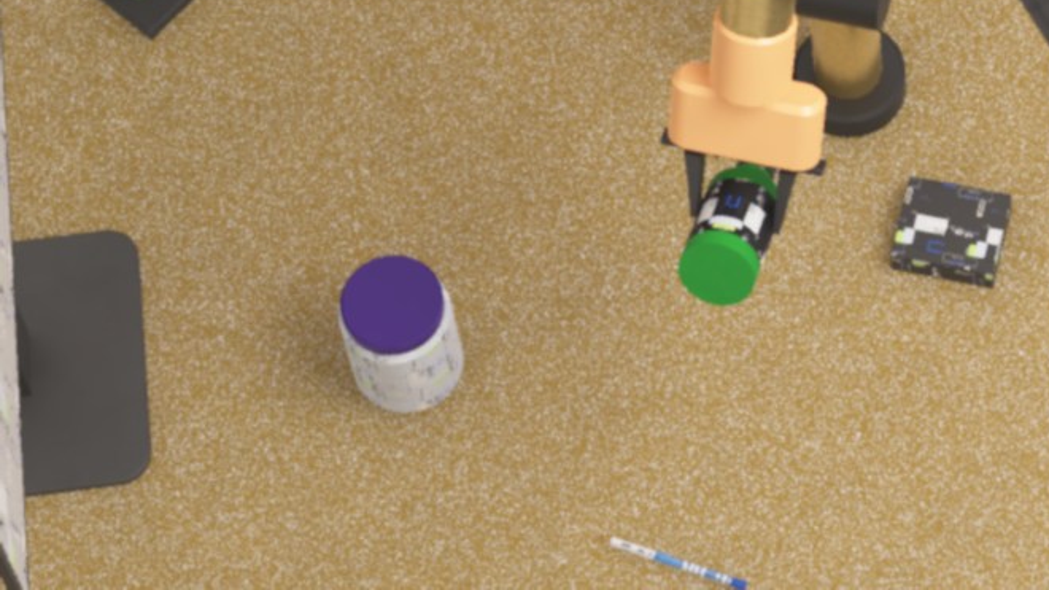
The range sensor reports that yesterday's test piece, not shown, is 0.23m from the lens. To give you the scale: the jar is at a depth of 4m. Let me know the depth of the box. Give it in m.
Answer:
4.11
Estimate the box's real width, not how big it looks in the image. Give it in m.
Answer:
0.08
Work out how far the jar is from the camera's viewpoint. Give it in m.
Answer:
4
